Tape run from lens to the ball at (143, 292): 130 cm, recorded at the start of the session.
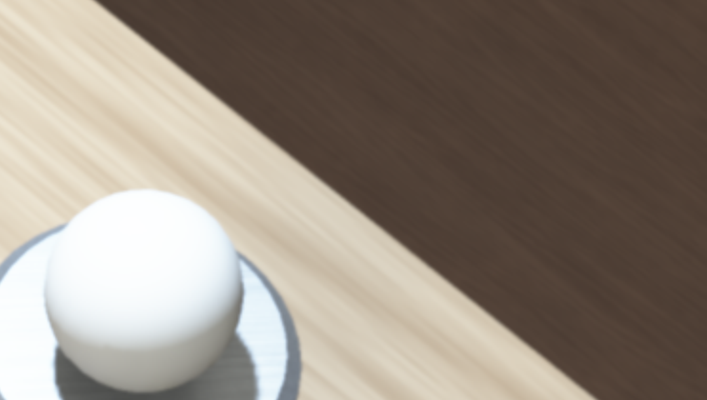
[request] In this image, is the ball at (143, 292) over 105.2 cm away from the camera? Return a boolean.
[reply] true
